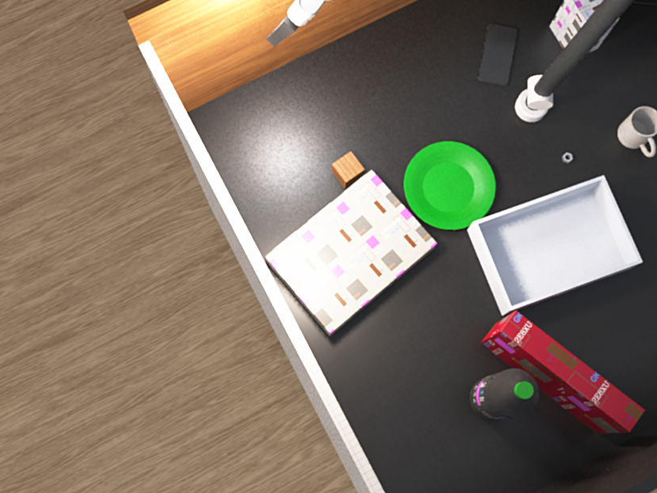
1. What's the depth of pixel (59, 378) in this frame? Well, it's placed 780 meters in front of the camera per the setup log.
780 meters can't be right. It looks like about 2.66 meters.
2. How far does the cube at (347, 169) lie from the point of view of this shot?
Around 1.92 meters.
